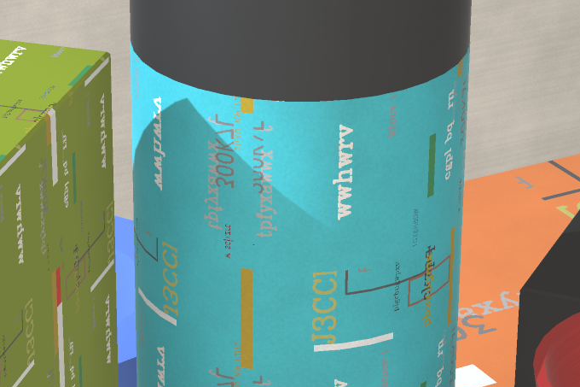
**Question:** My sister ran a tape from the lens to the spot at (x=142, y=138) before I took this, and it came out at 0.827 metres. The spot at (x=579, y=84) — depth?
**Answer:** about 1.763 metres

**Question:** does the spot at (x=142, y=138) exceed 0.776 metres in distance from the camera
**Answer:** yes

